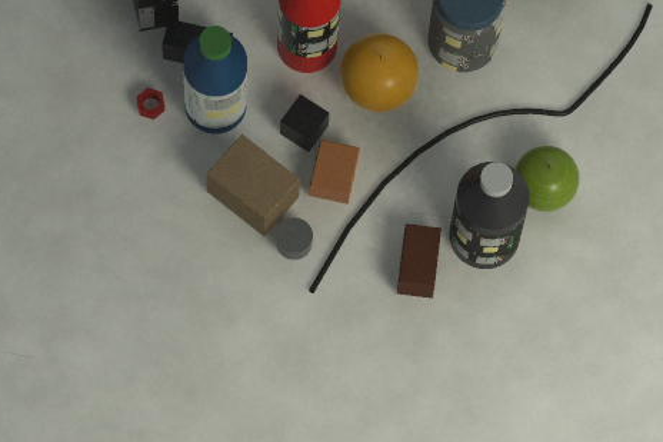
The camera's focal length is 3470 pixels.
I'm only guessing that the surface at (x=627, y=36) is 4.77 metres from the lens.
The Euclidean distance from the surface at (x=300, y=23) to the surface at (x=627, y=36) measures 0.35 metres.
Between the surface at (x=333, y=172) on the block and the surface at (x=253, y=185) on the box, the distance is 0.08 metres.
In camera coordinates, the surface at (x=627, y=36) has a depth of 3.46 metres.
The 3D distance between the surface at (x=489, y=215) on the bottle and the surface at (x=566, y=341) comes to 0.17 metres.
